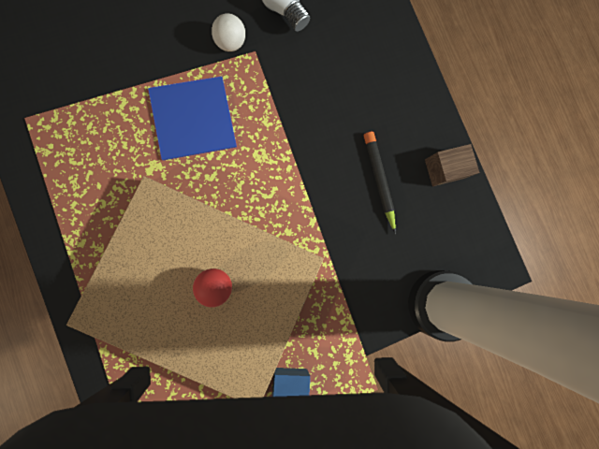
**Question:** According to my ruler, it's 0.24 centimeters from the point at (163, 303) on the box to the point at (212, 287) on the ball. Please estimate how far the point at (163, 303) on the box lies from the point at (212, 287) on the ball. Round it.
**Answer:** It looks closer to 8 centimeters, so I'd double-check that 0.24 centimeters.

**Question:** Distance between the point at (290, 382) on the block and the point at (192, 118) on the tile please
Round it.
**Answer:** 35 centimeters

